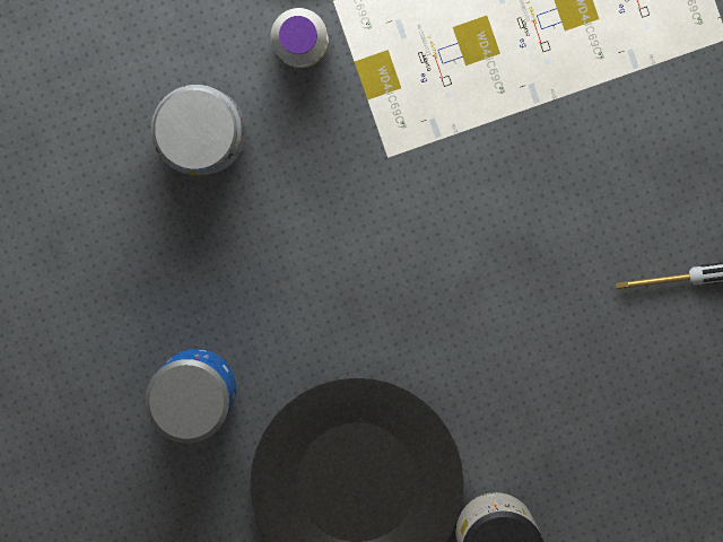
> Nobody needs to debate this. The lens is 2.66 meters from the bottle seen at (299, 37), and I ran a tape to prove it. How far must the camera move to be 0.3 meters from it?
2.36 meters
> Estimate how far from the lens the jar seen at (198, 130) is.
2.64 meters
